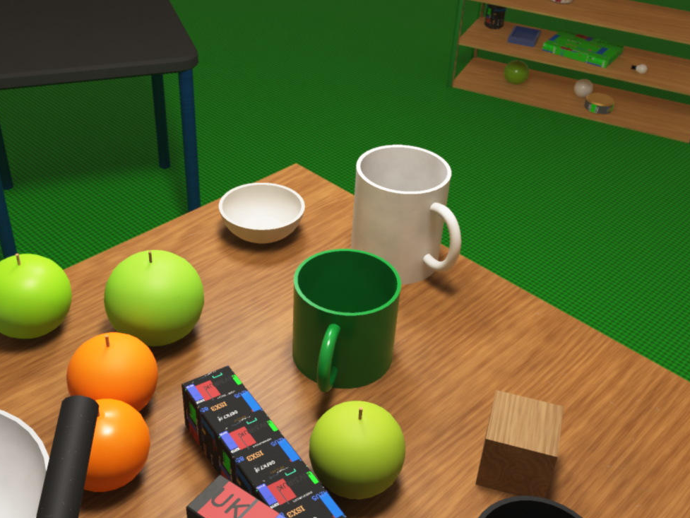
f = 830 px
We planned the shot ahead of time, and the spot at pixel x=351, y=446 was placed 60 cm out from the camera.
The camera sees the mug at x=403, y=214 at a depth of 80 cm.
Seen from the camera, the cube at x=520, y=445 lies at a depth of 62 cm.
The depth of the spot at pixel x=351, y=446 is 60 cm.
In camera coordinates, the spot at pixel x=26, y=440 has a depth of 62 cm.
